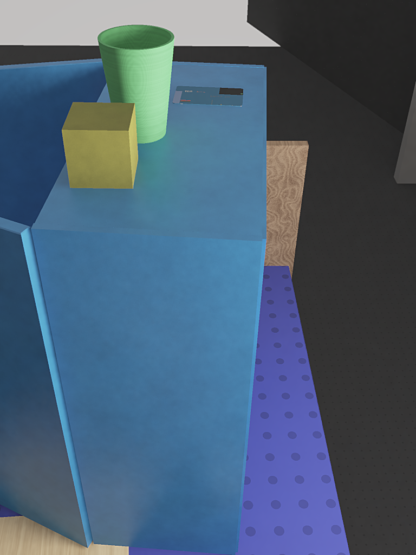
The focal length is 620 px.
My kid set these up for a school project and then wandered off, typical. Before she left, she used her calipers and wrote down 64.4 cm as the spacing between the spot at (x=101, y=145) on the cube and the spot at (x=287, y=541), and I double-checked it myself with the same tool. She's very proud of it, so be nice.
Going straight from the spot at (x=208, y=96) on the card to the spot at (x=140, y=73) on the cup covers 17.3 cm.
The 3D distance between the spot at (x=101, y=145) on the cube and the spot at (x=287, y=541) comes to 64.4 cm.
